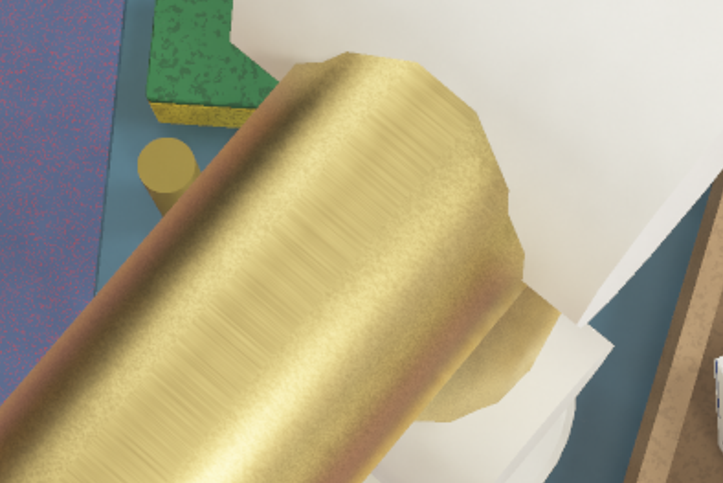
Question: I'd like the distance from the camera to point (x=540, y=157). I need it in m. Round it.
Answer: I'd estimate 0.4 meters.

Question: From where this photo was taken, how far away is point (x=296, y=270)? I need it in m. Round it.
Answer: Approximately 0.41 meters.

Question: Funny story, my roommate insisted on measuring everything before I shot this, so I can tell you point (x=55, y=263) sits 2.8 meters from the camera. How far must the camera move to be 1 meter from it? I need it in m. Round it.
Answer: That would be 1.8 meters.

